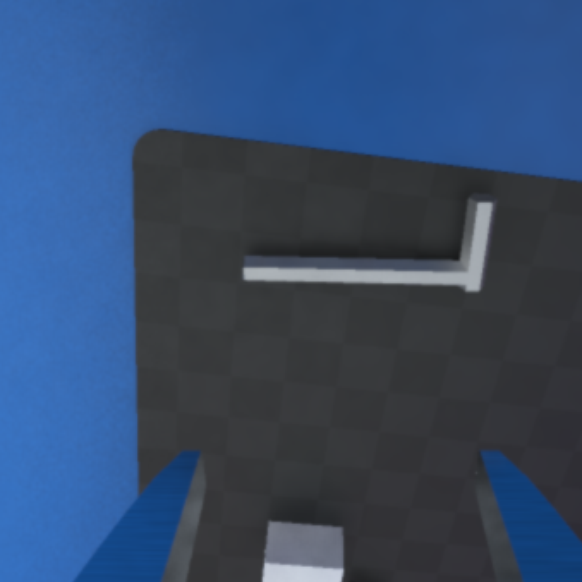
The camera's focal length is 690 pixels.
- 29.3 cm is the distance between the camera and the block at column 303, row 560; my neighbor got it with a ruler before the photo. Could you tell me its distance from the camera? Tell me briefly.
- I'll go with the given 29.3 cm.
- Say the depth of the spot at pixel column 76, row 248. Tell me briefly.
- 24.9 cm from the camera.
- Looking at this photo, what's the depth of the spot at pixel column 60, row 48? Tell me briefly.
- That's 21.5 cm.
